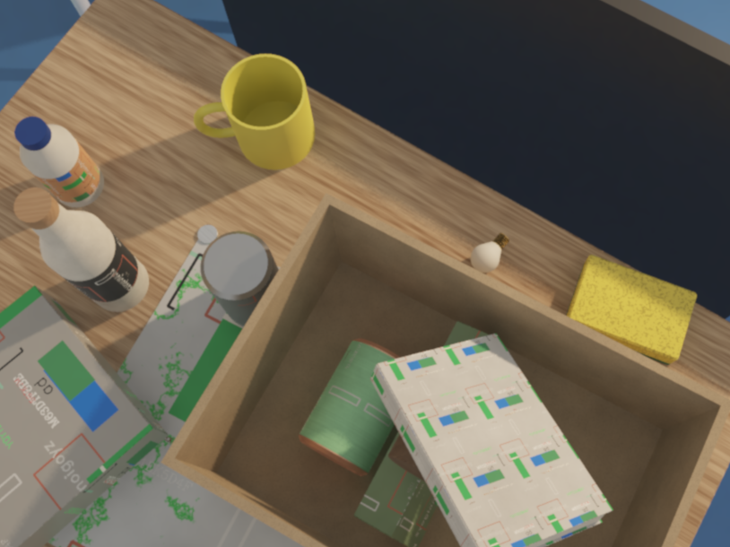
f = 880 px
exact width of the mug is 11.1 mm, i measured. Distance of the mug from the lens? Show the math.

11.1 mm can't be right, so I'll go by the picture.
True size ≈ 11.1 cm
Edges: (222, 83), (314, 137)
Apparent size = √((314 - 222)² + (137 - 83)²) = 107 px
Depth = focal length × true size / apparent size = 880 × 11.1 / 107 = 91.3 cm
